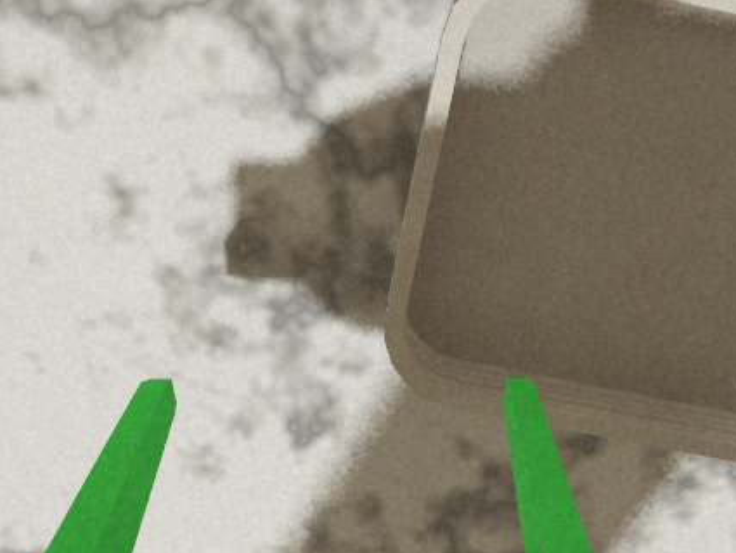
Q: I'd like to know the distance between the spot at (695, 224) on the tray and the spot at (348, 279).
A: 7.5 cm.
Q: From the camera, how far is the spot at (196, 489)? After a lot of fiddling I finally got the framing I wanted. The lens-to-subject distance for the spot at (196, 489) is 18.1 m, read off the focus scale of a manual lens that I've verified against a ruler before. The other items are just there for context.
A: I think there's been a mix-up: it looks like 18.1 cm, not 18.1 m.
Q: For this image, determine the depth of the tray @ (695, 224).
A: 14.5 cm.
